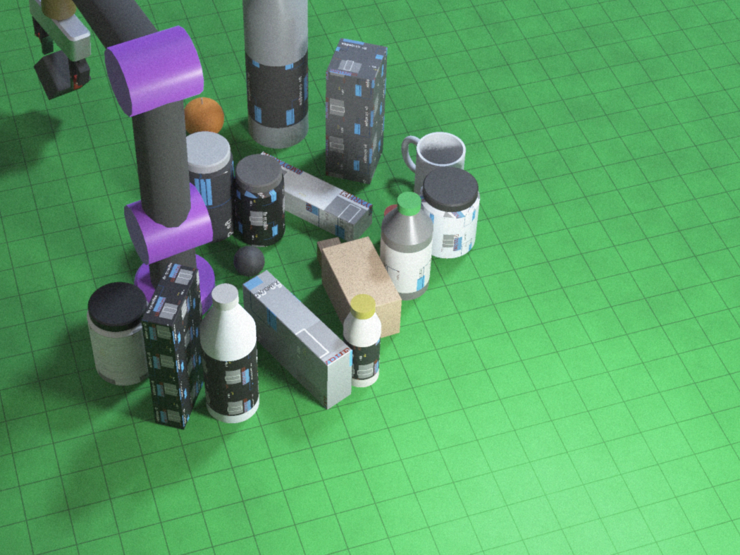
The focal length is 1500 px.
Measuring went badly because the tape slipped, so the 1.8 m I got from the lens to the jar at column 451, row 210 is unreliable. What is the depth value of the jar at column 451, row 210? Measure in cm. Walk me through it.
Real size ≈ 7.0 cm
Edges: (425, 212), (478, 212)
Apparent size = 478 - 425 = 53 px
Distance = focal length * real size / apparent size = 1500 * 7.0 / 53 = 198.1 cm
